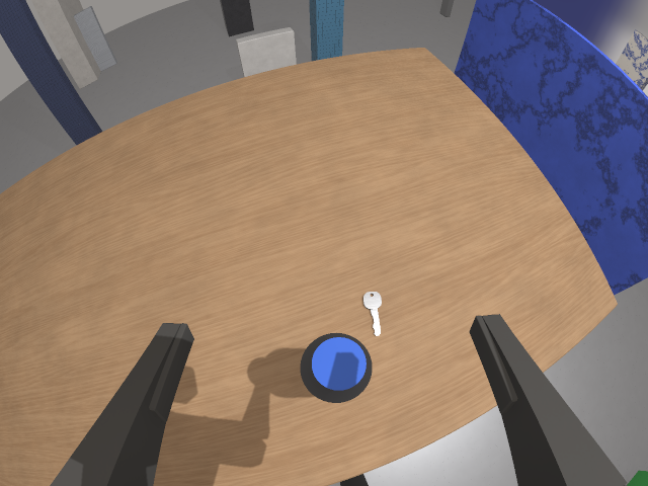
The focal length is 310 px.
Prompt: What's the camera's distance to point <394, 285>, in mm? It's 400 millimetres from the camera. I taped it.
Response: 400 millimetres

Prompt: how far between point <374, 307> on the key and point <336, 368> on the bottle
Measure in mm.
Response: 209 millimetres

